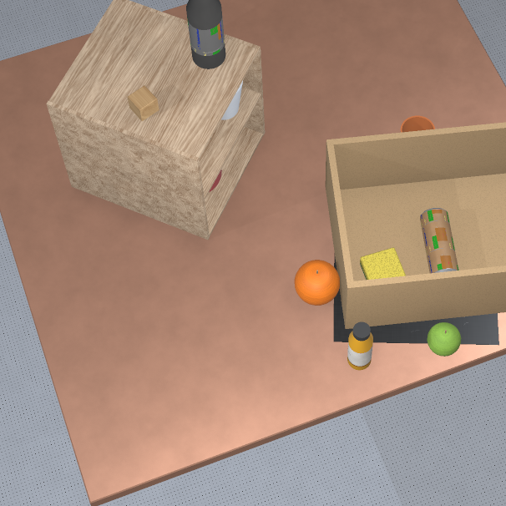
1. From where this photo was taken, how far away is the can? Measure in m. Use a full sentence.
Measured from the camera, the can is 2.44 meters away.
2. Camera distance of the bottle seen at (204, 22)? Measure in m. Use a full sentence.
In camera coordinates, the bottle seen at (204, 22) has a depth of 2.24 meters.
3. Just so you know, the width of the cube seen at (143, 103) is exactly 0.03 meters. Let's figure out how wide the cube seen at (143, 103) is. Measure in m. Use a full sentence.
Edge to edge, the cube seen at (143, 103) spans 0.03 meters.
